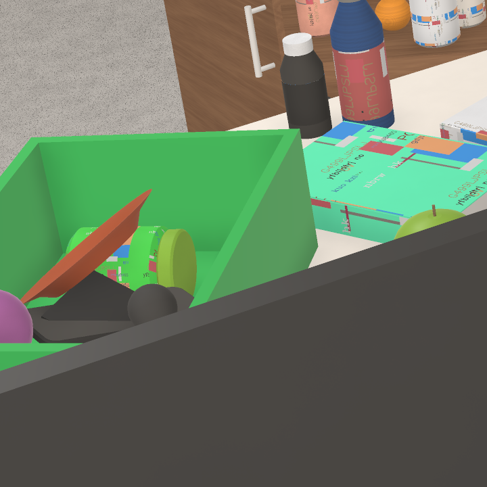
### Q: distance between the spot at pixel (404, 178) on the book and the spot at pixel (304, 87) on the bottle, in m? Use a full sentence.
A string stretched from the spot at pixel (404, 178) on the book to the spot at pixel (304, 87) on the bottle would measure 0.21 m.

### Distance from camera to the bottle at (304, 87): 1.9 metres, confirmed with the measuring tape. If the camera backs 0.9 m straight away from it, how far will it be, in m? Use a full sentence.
Going by the figure you gave, it's 2.8 m.

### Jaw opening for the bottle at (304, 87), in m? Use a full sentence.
The width of the bottle at (304, 87) is 0.04 m.

